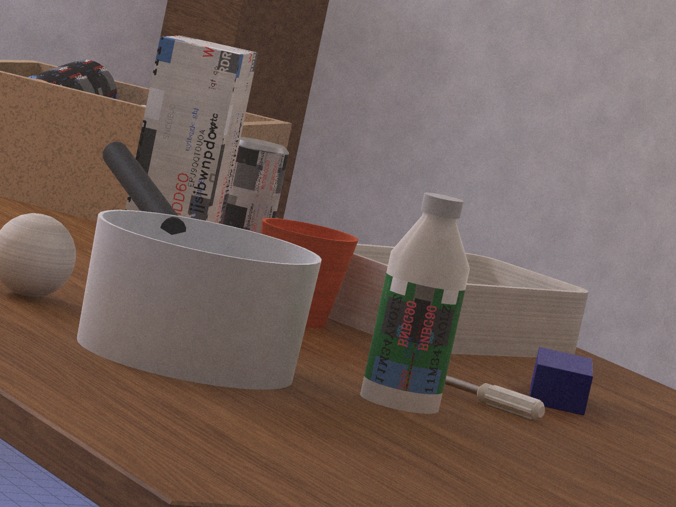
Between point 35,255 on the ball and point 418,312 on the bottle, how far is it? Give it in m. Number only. 0.32
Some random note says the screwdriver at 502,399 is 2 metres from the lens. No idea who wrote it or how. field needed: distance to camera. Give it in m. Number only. 2.15
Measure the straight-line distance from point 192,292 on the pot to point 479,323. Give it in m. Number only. 0.46
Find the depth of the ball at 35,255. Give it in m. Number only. 2.18
